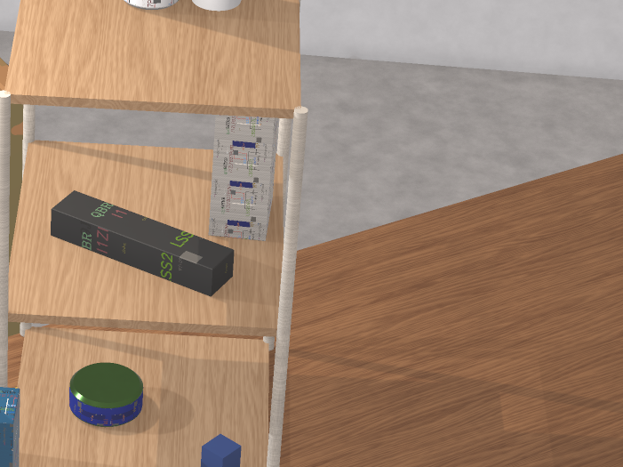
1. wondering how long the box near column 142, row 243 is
0.21 meters.
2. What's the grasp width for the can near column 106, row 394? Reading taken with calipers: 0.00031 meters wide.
It looks closer to 0.08 meters, so I'd double-check that 0.00031 meters.
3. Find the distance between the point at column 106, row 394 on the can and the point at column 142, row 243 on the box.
0.28 meters.
